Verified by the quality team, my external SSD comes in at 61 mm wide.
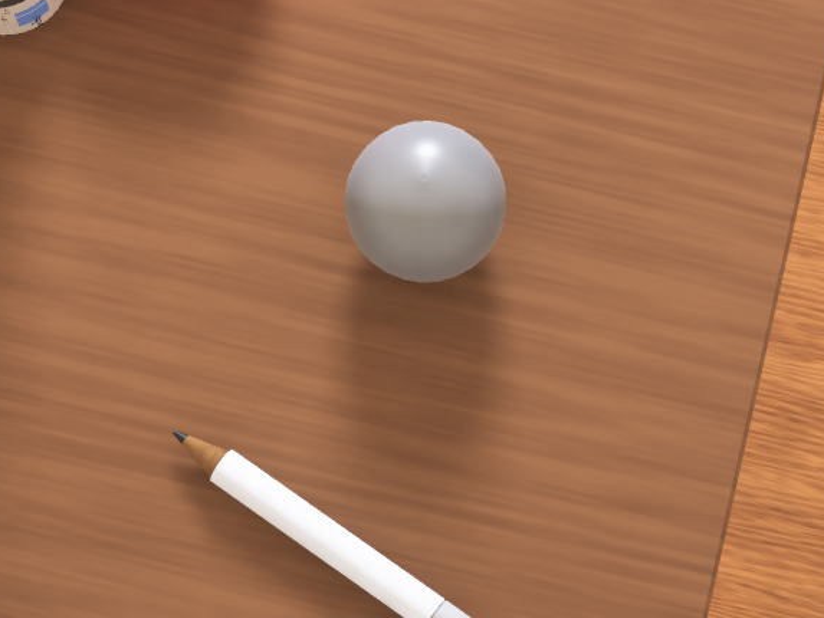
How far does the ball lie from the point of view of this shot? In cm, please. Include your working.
Actual span ~ 6.5 cm
Opposite edges: (345, 201), (505, 201)
Span in pixels = 505 - 345 = 160 px
Focal length ~ 2790 px
Distance = focal length * actual span / span in pixels = 2790 * 6.5 / 160 = 113.3 cm
